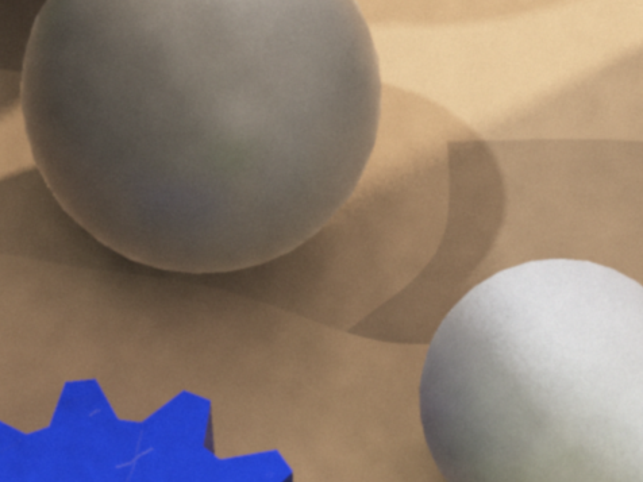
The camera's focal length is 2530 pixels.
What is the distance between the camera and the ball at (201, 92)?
261 millimetres.
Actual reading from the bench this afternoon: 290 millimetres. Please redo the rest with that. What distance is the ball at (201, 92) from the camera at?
The camera is 290 millimetres from the ball at (201, 92).
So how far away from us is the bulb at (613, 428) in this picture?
274 millimetres.
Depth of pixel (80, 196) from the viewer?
That's 301 millimetres.
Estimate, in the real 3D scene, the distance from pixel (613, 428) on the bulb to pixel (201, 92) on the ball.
61 millimetres
